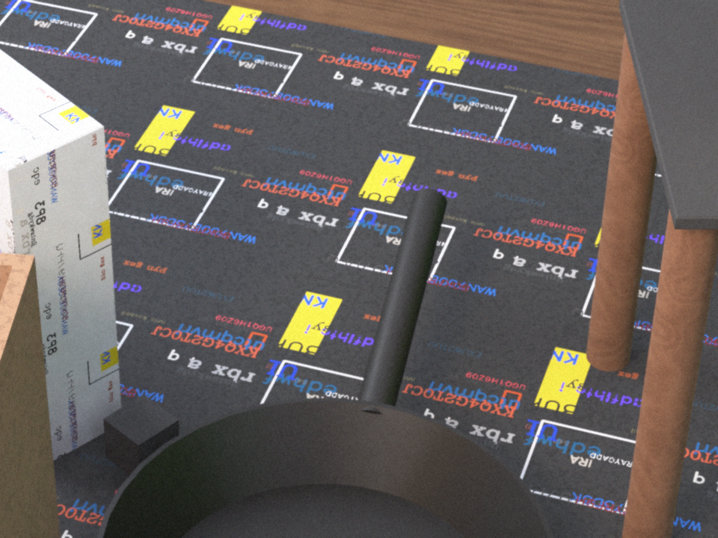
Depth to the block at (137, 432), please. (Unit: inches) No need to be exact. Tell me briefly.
47 inches.
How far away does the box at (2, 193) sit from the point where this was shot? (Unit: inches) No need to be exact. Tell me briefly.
Maybe 43 inches.
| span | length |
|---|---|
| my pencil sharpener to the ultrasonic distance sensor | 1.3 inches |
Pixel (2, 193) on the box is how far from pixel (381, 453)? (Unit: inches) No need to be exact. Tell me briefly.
approx 10 inches
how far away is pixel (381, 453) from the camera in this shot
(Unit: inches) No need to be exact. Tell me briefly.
48 inches from the camera.
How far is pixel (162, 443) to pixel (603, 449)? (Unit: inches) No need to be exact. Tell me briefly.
Around 10 inches.
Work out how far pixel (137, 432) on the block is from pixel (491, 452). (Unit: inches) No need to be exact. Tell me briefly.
I'd say 8 inches.
